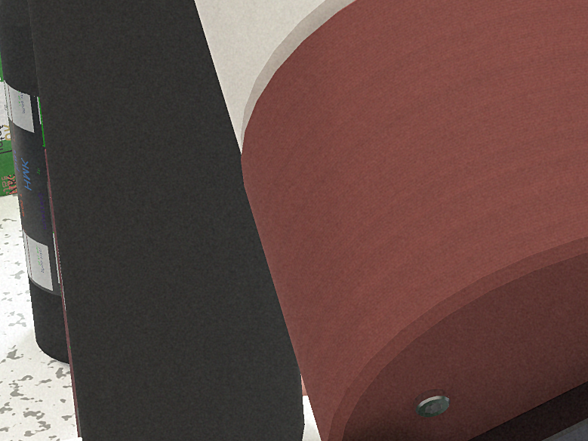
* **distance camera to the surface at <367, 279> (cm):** 29.2
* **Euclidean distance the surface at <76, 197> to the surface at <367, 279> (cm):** 36.3
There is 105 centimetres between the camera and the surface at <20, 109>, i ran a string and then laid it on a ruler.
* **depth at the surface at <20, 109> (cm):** 105
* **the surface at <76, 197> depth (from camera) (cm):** 64.7
